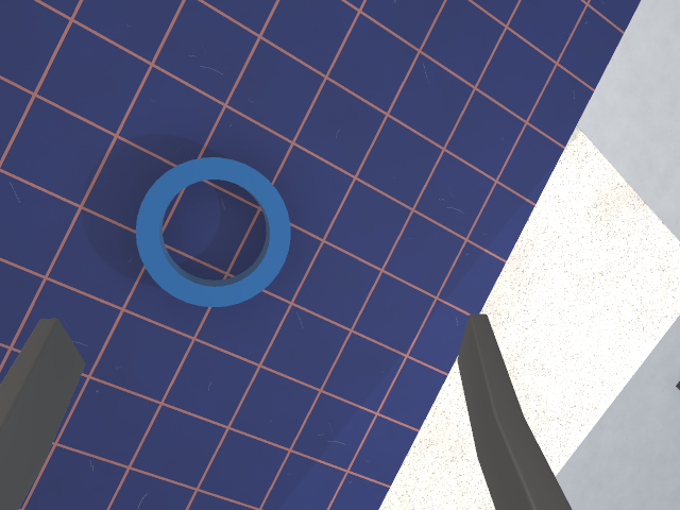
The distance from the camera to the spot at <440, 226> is 0.43m.
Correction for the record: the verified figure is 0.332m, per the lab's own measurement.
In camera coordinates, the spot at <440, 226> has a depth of 0.332m.
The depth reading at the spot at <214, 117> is 0.289m.
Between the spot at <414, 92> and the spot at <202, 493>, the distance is 0.279m.
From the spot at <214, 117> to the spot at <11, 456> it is 0.229m.
